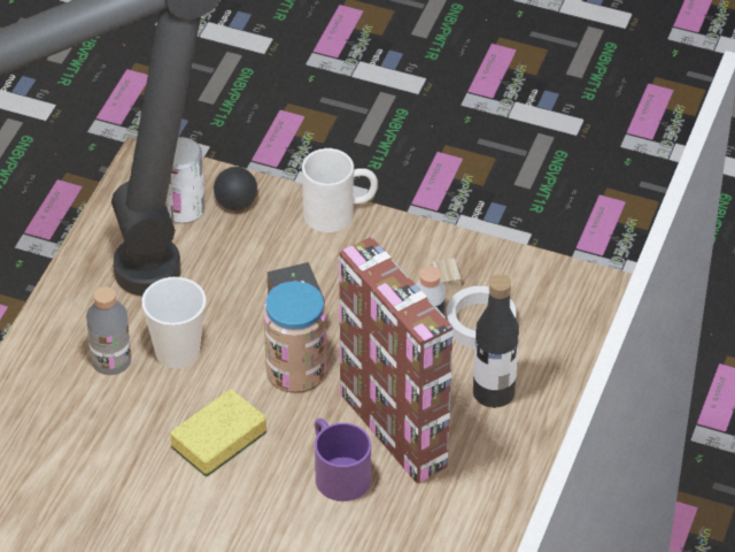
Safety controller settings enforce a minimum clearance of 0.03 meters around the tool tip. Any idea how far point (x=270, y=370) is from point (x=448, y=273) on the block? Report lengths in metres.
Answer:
0.32 meters
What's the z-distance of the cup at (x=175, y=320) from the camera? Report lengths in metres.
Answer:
3.89 meters
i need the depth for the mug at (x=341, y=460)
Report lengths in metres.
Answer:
3.76 meters
